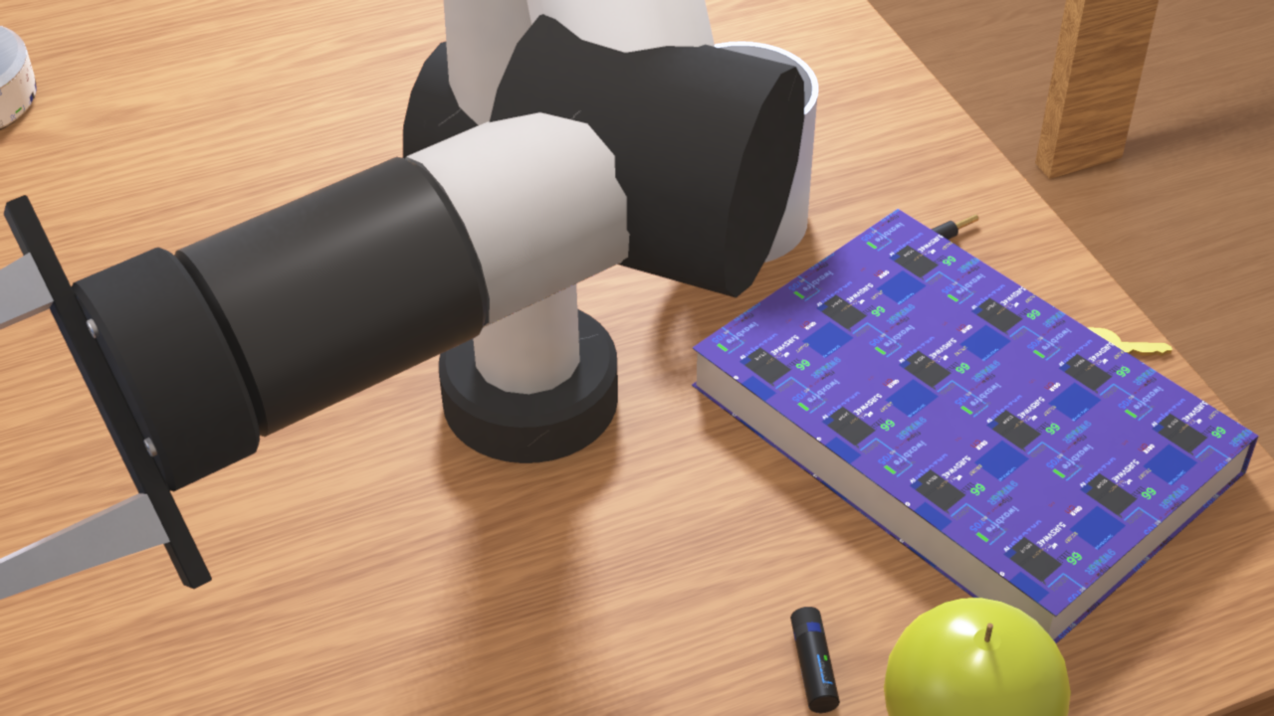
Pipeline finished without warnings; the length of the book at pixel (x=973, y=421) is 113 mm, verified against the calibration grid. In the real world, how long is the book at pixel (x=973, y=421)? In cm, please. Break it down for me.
Physical size = 11.3 cm (from the question)
So the length is 11.3 cm.
